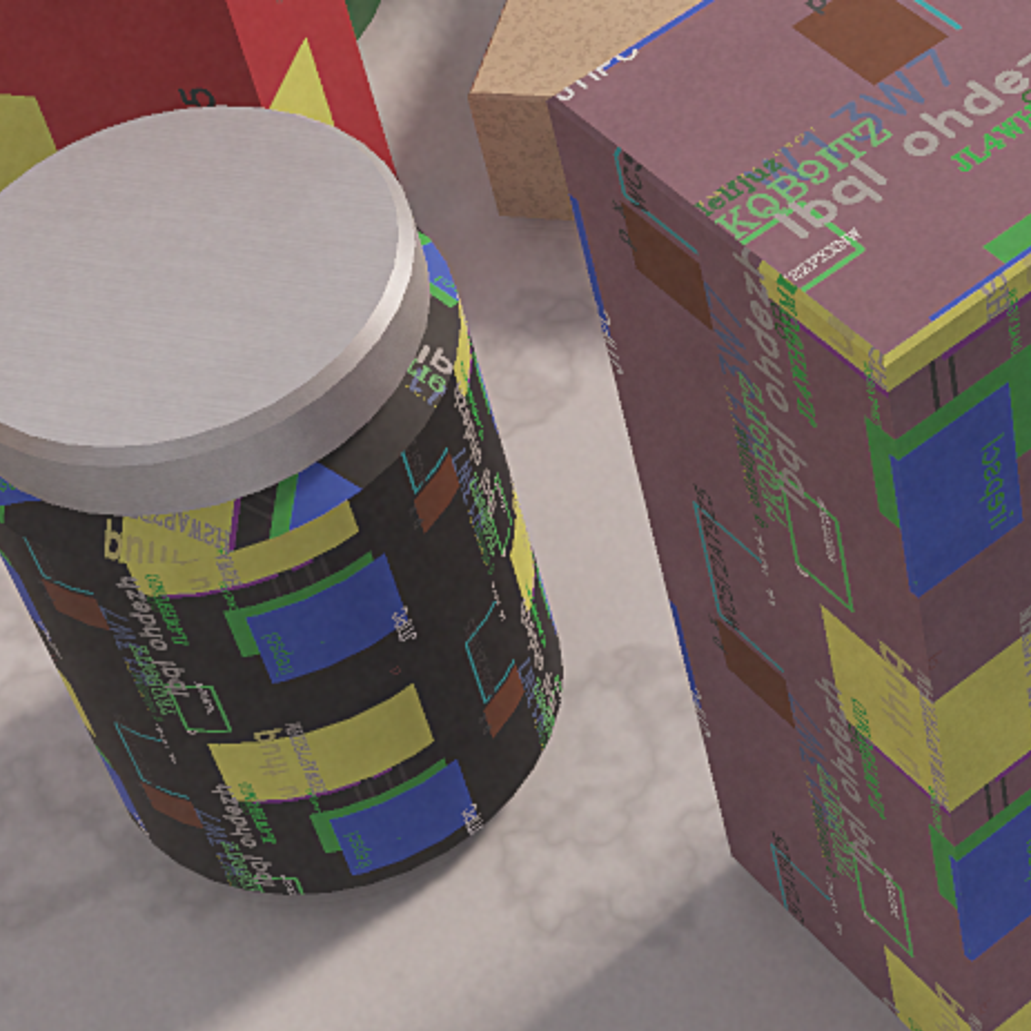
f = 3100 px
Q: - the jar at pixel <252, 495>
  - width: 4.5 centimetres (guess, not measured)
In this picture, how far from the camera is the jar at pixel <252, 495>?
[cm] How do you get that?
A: Actual span ≈ 7.8 cm
Edge pixels: (29, 613), (483, 385)
Span in the image = sqrt((483 - 29)^2 + (613 - 385)^2) = 508 px
Distance = focal length * actual span / span in the image = 3100 * 7.8 / 508 = 47.6 cm
